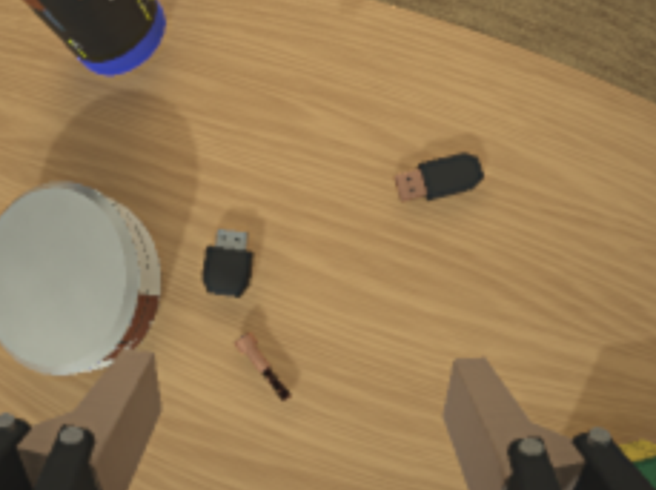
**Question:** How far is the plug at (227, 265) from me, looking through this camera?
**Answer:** 20.7 cm

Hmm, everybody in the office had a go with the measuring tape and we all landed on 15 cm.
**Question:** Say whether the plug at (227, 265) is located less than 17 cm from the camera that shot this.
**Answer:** Yes

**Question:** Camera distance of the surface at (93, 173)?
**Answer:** 16.2 cm

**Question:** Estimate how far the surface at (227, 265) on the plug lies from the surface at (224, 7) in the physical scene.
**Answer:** 10 cm

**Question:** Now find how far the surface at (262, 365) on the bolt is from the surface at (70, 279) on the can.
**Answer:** 6.4 cm

